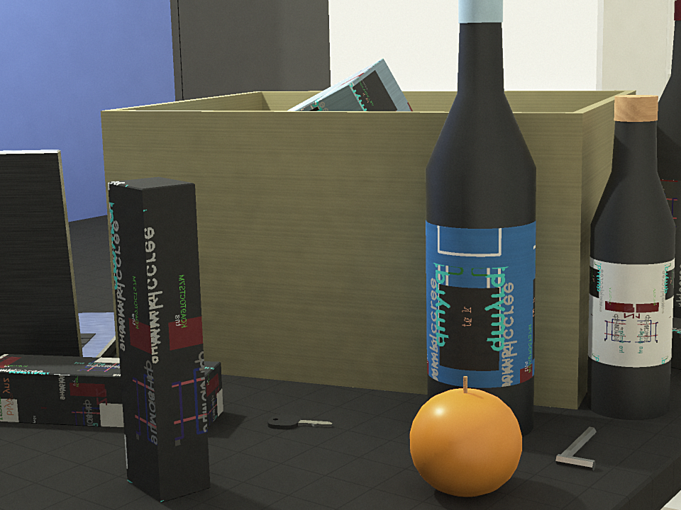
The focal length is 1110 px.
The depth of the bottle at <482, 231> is 28.8 inches.
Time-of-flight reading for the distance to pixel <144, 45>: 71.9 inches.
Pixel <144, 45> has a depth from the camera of 71.9 inches.
